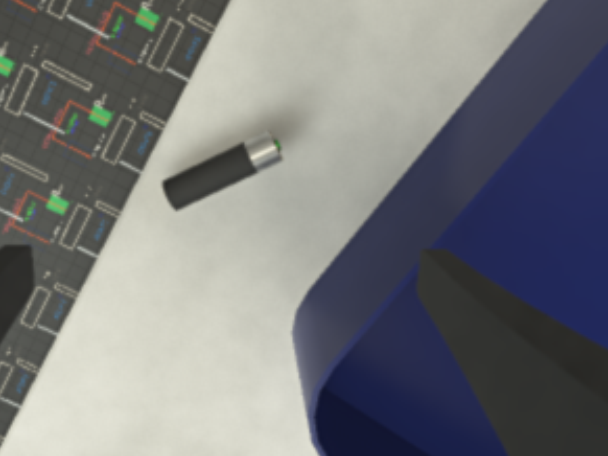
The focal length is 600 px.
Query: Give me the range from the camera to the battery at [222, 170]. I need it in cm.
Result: In camera coordinates, the battery at [222, 170] has a depth of 24 centimeters.
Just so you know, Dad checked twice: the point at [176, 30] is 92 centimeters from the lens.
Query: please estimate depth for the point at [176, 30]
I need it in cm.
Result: The distance between the lens and the point at [176, 30] is 92 centimeters.
